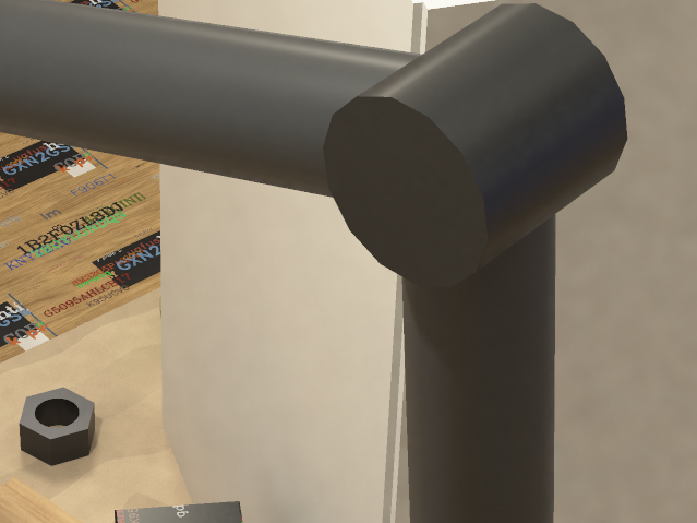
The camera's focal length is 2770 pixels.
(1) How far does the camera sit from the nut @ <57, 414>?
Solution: 157 cm
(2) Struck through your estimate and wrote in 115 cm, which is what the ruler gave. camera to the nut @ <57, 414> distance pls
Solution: 115 cm
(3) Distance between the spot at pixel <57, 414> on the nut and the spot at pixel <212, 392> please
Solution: 13 cm
